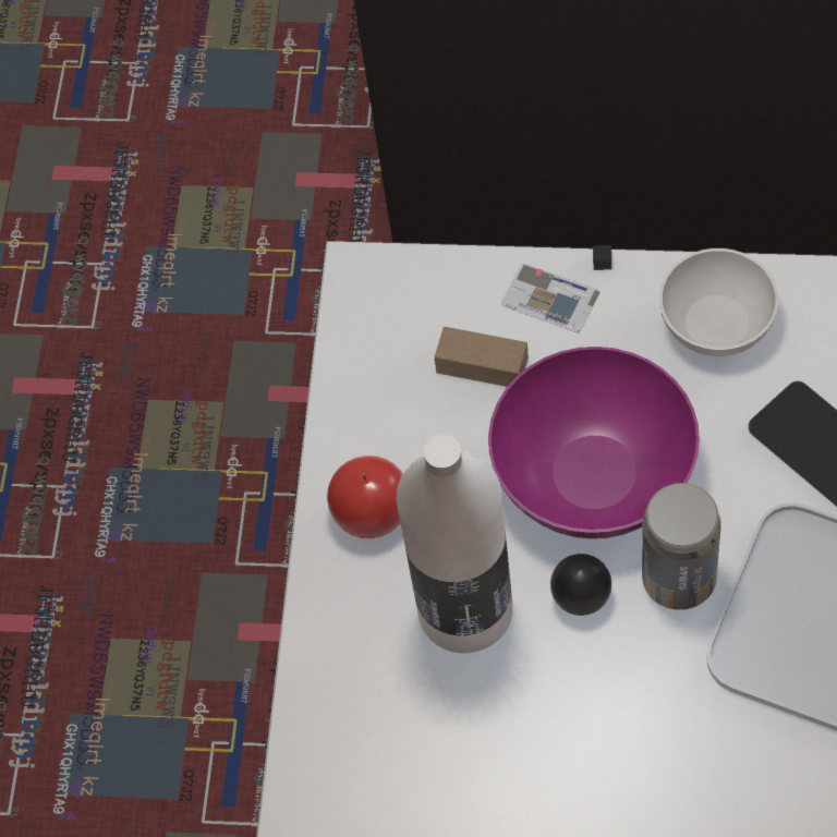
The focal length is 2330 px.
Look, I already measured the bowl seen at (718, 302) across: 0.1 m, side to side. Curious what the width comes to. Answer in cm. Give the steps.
Physical size = 10.0 cm (your figure)
There's nothing to calculate: the width is 10.0 cm.
